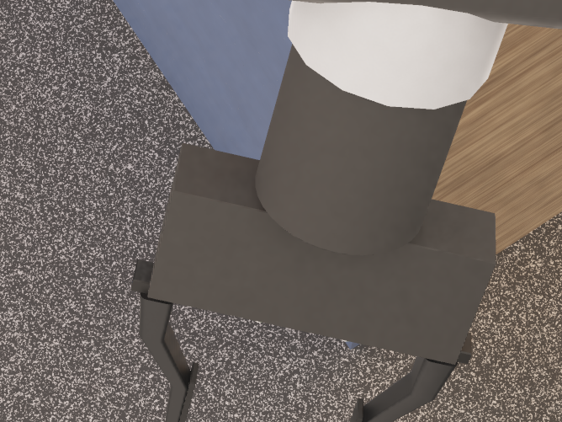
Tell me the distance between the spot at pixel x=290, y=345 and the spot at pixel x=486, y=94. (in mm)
approx. 744 millimetres
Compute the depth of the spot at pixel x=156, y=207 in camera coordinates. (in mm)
approx. 2044 millimetres
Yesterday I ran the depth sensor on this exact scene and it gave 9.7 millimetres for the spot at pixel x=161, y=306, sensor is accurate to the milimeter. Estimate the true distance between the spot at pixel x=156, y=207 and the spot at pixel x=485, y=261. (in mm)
approx. 1371 millimetres
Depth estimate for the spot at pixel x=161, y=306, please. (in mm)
That 9.7 millimetres doesn't fit this picture. I'd estimate 723 millimetres.
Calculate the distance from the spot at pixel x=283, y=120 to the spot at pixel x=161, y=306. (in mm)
approx. 106 millimetres
